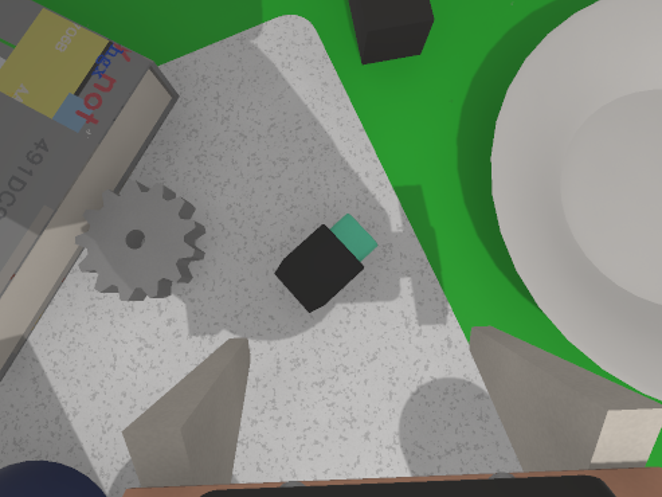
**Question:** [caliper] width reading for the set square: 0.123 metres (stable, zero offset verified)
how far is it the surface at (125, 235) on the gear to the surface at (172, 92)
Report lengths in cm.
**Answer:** 6.4

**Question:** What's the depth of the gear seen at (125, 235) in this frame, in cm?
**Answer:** 12.1

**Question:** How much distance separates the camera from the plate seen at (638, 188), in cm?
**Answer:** 13.6

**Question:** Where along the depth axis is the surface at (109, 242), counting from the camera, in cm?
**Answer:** 12

